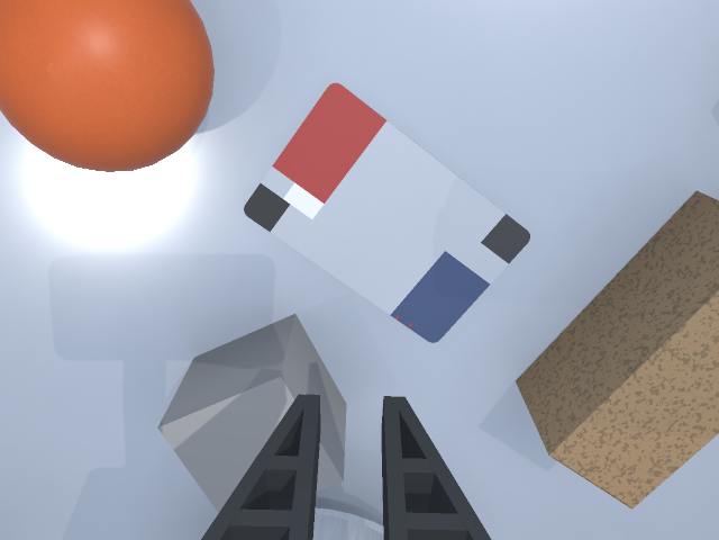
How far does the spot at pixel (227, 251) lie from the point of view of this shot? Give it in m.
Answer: About 0.206 meters.
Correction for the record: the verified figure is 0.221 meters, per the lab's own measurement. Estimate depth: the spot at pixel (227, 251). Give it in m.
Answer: 0.221 meters.
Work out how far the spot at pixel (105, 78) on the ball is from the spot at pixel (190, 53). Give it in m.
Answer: About 0.024 meters.
